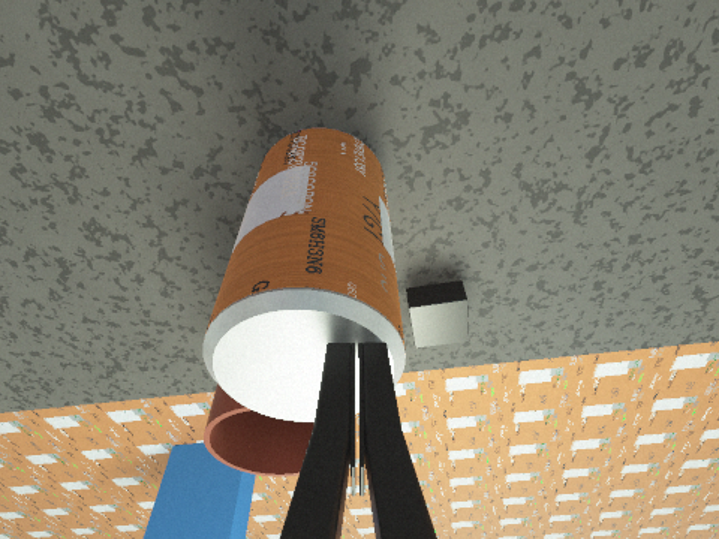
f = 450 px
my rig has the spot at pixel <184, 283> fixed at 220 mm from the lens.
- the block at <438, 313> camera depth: 216 mm
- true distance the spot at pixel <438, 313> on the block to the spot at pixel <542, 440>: 1669 mm
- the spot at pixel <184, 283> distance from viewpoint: 220 mm
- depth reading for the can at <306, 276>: 102 mm
